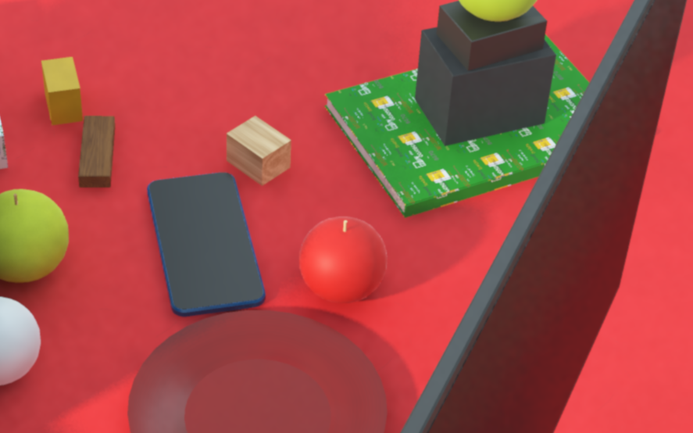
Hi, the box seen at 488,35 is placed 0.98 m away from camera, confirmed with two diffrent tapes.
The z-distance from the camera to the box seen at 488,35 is 0.98 m.
